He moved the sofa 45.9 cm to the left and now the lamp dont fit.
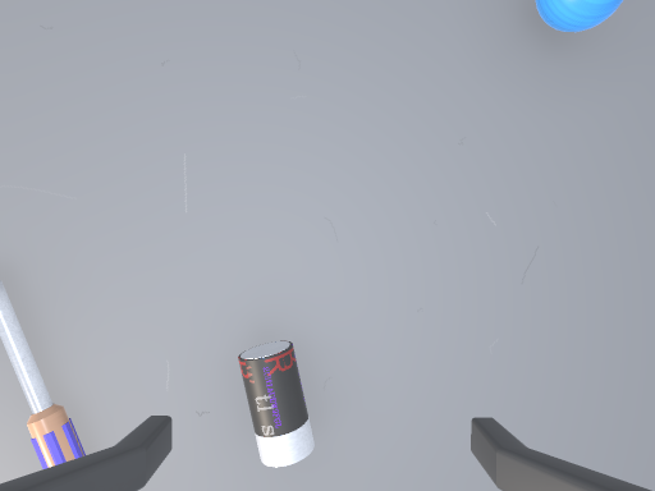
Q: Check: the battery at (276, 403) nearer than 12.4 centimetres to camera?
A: no
